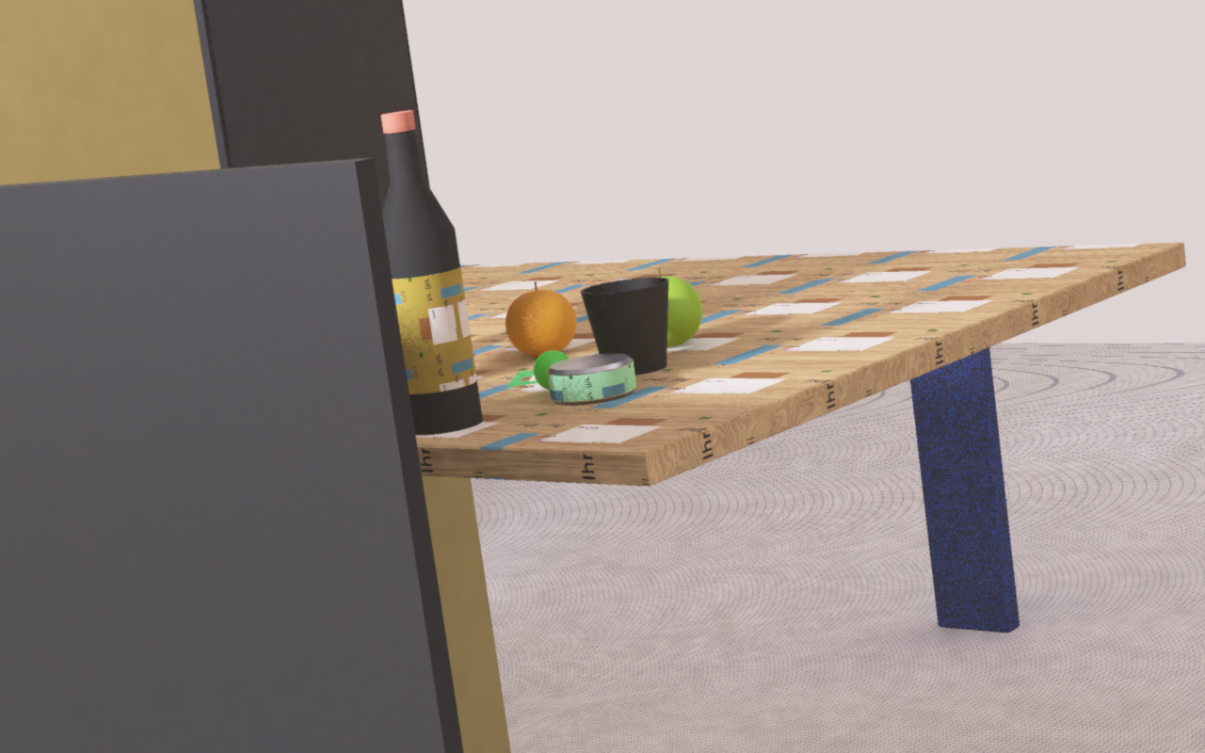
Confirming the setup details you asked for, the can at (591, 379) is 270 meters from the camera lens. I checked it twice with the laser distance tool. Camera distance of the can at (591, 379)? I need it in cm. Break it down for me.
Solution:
270 meters can't be right, so I'll go by the picture.
Actual size ~ 8.3 cm
Edge pixels: (549, 385), (634, 373)
Size in pixels = sqrt((634 - 549)**2 + (385 - 373)**2) = 86 px
Focal length ~ 2390 px
Distance = focal length * actual size / size in pixels = 2390 * 8.3 / 86 = 230.7 cm
